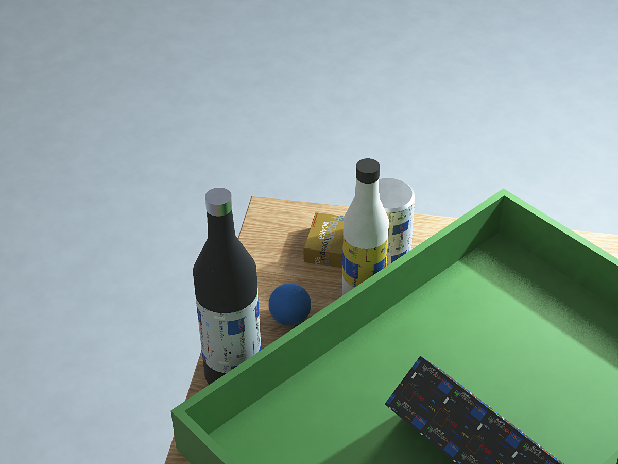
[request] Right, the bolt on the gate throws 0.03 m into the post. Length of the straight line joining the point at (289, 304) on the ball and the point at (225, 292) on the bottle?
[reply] A straight line from the point at (289, 304) on the ball to the point at (225, 292) on the bottle would be 0.19 m long.
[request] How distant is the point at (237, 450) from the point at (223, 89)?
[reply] As the crow flies, the point at (223, 89) to the point at (237, 450) is 1.79 m.
